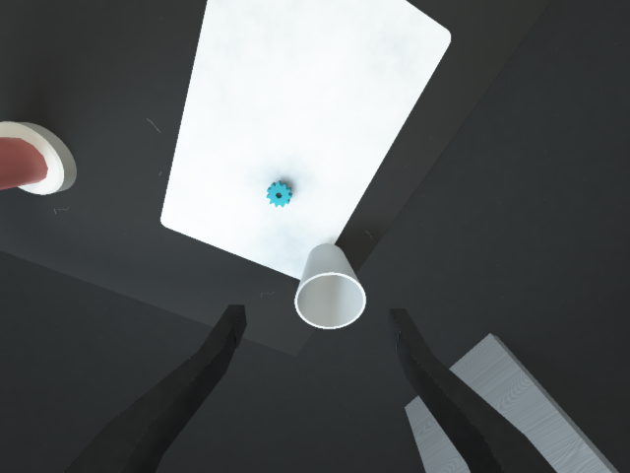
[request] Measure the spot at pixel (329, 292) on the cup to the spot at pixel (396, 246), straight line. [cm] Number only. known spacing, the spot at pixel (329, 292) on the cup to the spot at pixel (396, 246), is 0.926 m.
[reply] 92.6
